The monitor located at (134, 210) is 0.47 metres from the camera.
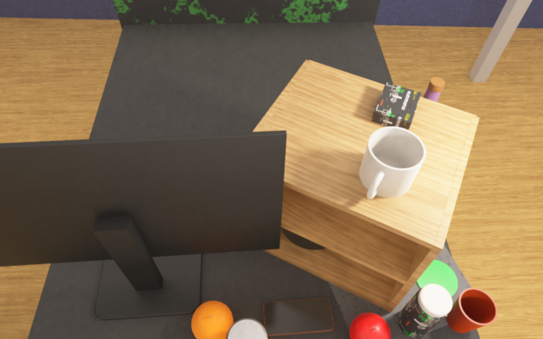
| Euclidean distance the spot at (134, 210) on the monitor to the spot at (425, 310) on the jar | 0.386 metres. |
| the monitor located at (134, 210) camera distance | 0.47 metres. |
